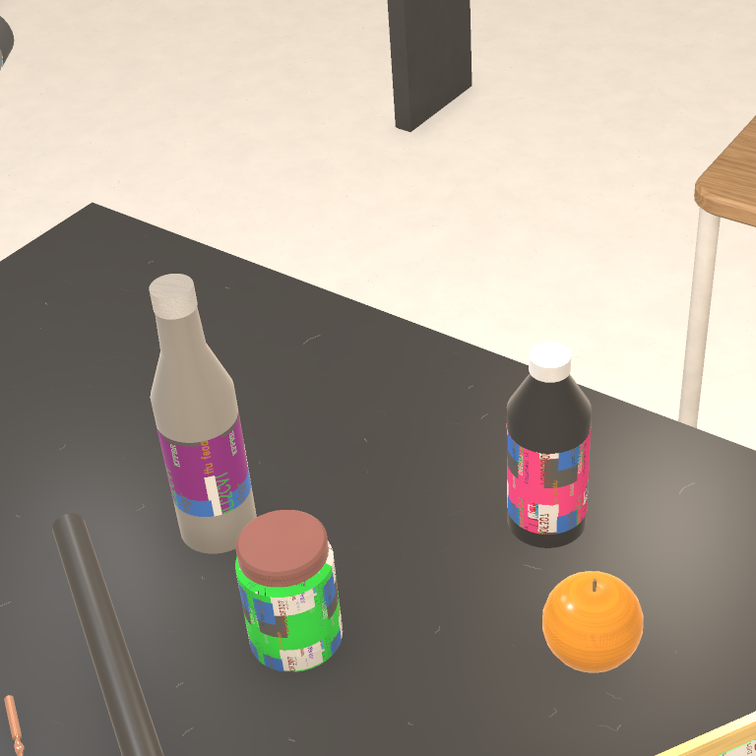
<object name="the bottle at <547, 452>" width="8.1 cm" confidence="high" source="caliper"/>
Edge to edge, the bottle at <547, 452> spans 8.1 cm.
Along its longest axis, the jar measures 15.5 cm.
